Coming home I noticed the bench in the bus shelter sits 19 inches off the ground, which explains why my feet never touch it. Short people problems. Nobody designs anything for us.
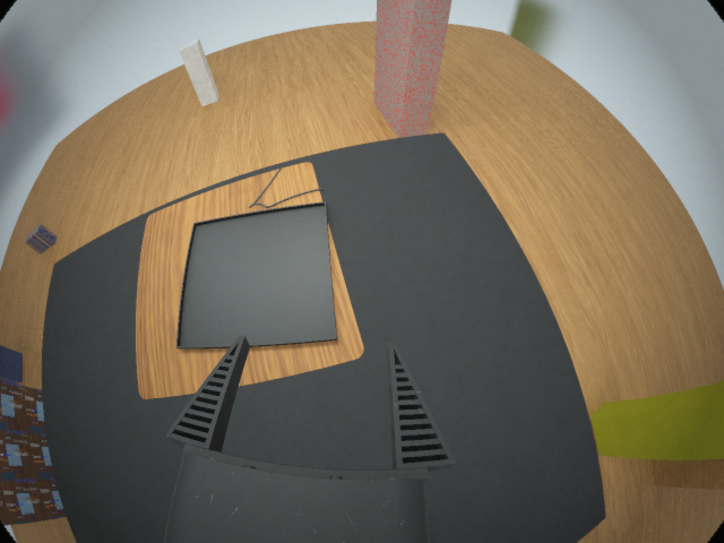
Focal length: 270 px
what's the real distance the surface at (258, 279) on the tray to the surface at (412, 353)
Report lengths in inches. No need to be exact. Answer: about 10 inches
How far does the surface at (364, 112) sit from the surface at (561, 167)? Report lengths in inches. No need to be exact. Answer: about 62 inches
